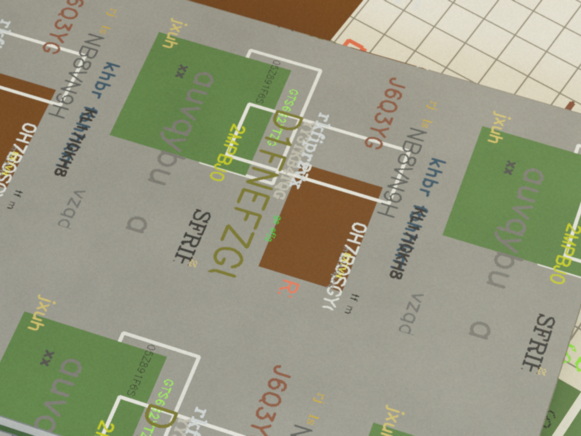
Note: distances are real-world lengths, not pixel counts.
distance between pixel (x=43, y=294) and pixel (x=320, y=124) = 9.6 cm
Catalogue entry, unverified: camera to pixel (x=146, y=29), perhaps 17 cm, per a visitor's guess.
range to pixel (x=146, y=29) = 61.4 cm
